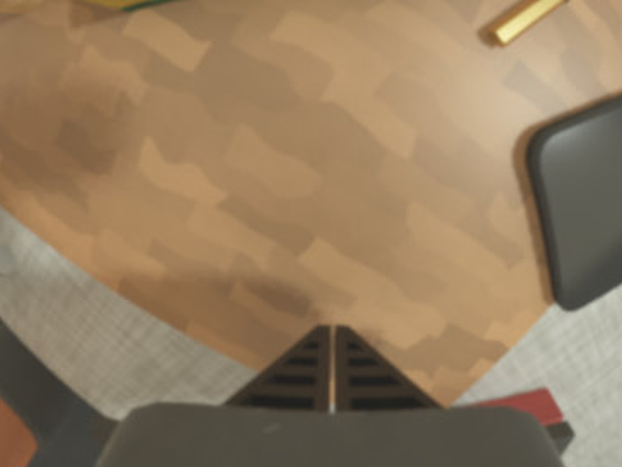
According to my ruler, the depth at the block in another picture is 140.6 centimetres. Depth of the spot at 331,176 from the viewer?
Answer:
Approx. 10.2 centimetres
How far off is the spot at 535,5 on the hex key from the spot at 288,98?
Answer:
Approx. 7.9 centimetres
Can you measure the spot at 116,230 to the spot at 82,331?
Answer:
Approx. 6.5 centimetres
